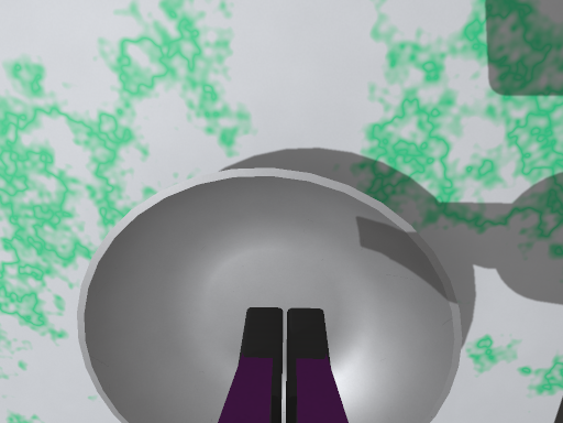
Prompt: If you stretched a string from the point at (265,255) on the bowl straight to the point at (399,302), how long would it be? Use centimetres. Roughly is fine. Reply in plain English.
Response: Approximately 6 centimetres.

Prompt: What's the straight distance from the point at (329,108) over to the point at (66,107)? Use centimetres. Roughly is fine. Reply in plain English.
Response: Straight line: 11 centimetres.

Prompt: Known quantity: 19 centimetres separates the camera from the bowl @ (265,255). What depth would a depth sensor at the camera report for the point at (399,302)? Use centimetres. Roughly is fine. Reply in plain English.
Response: The camera is 18 centimetres from the point at (399,302).

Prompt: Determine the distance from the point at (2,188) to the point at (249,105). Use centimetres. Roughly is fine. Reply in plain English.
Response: I get 12 centimetres.

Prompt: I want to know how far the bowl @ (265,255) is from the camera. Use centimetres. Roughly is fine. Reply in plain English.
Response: Based on your figure, 19 centimetres.

